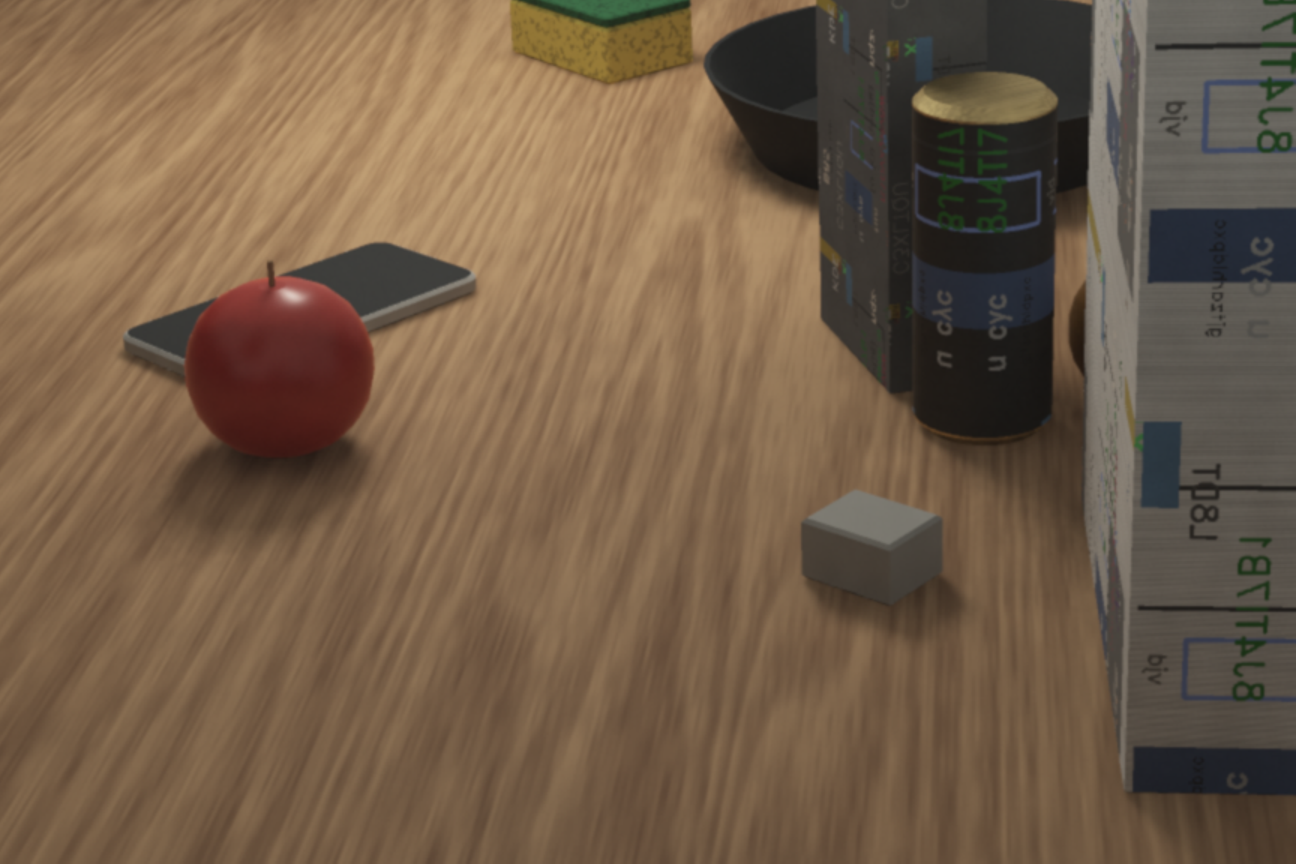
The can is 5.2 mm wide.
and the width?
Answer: About 5.2 centimeters, going by the photo. Is 5.2 mm a typo?
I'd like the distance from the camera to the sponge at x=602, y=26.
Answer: I'd estimate 148.2 centimeters.
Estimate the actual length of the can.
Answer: 14 centimeters or so.
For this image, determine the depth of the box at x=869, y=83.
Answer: The depth is 105.4 centimeters.
